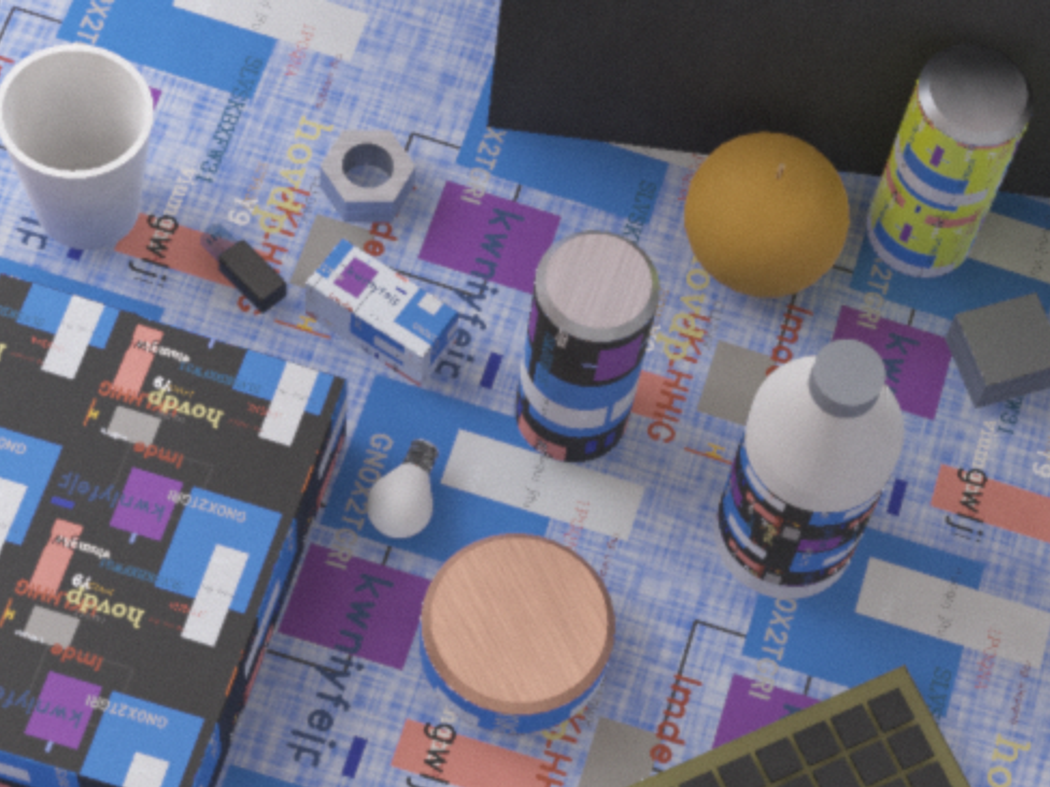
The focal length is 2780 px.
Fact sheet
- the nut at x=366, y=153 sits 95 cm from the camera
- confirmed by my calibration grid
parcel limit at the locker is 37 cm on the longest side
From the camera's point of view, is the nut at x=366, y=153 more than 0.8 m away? yes
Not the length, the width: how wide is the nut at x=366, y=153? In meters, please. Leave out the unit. 0.03
